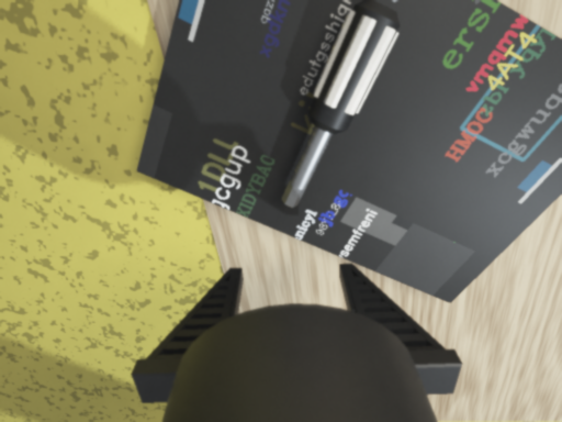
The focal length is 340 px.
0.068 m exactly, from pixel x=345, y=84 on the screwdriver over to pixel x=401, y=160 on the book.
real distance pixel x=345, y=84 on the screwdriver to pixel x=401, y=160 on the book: 0.068 m.
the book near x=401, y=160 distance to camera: 0.208 m.
